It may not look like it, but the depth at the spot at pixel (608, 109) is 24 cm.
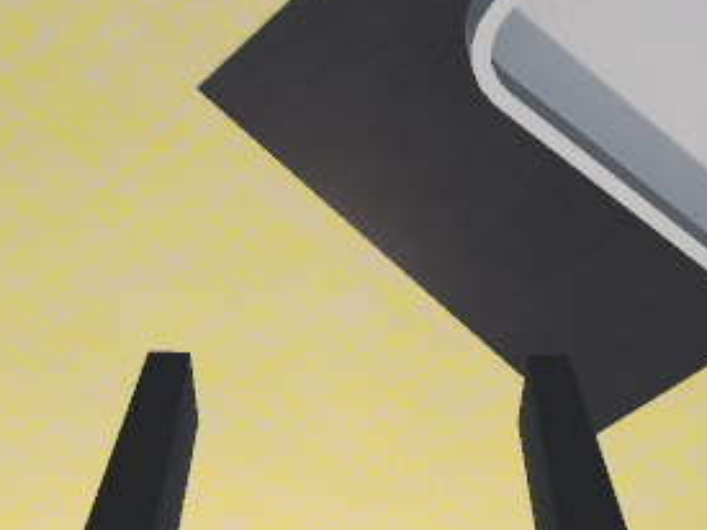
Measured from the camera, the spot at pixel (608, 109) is 24 cm away.
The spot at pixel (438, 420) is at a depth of 30 cm.
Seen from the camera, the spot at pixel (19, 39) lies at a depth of 23 cm.
